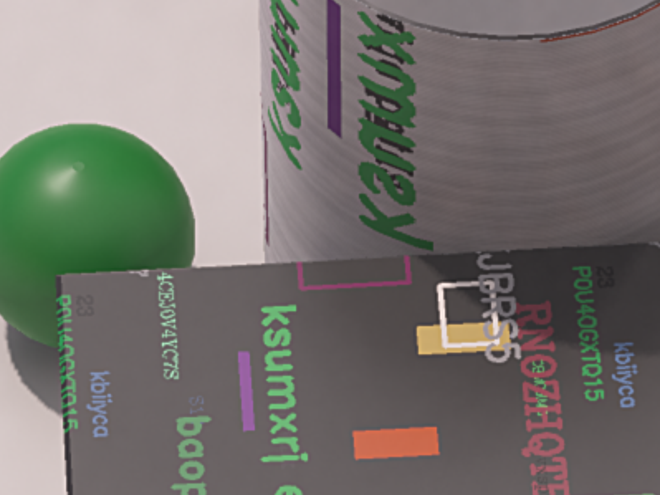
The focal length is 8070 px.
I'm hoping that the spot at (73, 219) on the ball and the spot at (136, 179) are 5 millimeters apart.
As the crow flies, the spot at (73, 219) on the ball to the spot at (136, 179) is 11 millimeters.
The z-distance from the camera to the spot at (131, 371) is 1056 millimeters.
